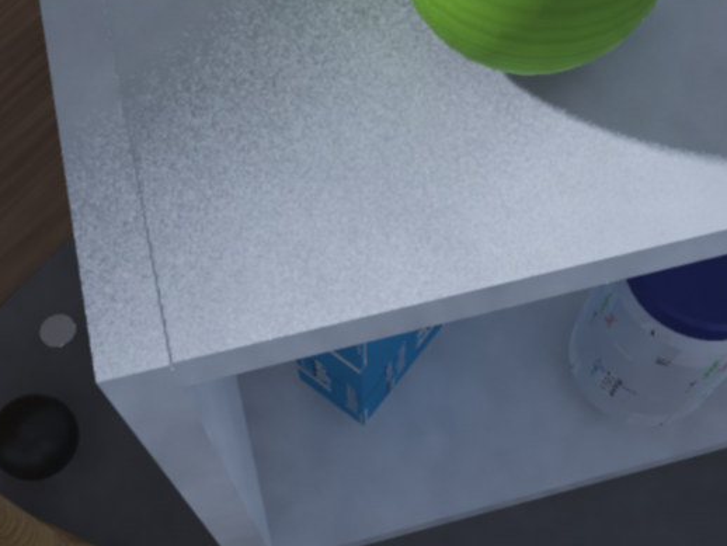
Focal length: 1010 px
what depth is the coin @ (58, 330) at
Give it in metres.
About 0.55 m.
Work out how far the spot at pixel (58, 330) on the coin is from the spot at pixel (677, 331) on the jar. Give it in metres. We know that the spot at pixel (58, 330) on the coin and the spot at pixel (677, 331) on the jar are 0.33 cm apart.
About 0.326 m, going by the photo. Is 0.33 cm a typo?
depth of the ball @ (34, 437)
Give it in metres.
About 0.485 m.
